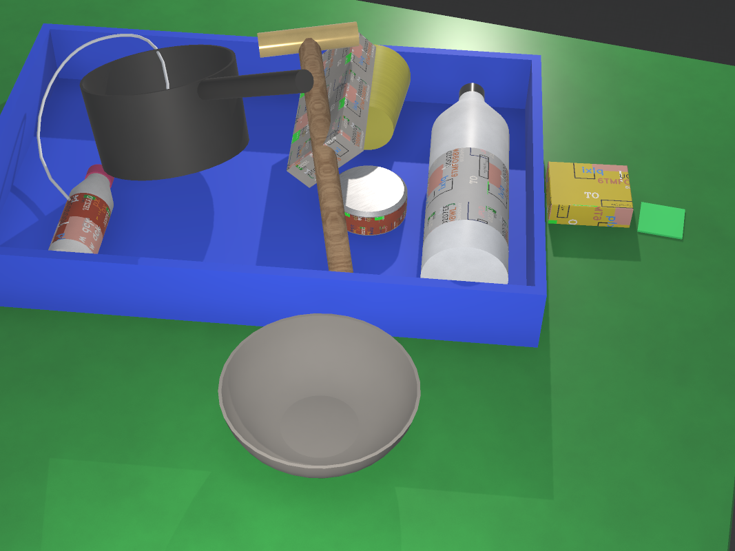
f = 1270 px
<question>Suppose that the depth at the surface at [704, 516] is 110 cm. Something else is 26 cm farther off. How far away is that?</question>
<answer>136 cm</answer>
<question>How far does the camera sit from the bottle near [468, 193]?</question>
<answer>126 cm</answer>
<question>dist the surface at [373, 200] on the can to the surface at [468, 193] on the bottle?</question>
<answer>11.6 cm</answer>
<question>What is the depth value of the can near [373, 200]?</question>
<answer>132.8 cm</answer>
